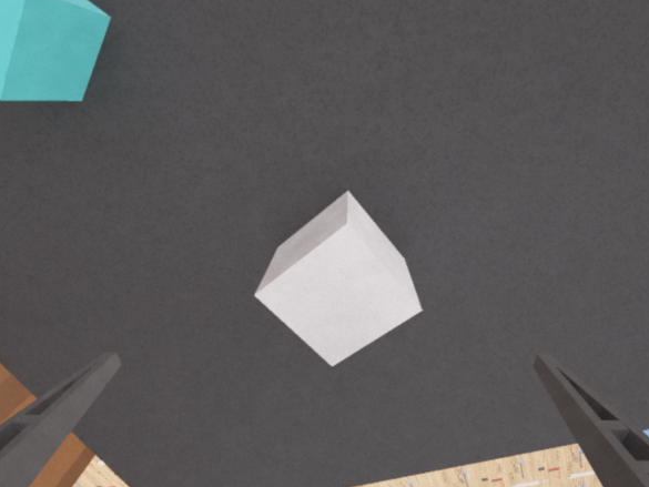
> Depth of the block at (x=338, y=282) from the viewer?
about 16 cm
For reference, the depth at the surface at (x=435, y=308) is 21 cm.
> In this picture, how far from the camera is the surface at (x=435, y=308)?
21 cm
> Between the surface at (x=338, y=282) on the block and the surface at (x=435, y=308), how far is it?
about 10 cm
